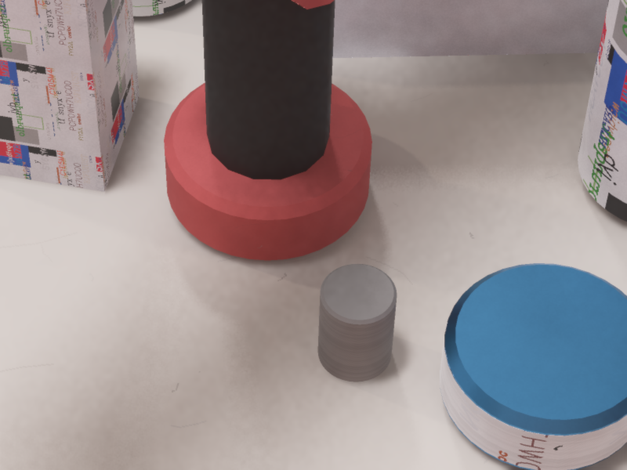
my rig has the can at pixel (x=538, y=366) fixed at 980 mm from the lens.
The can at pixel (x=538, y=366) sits 980 mm from the camera.
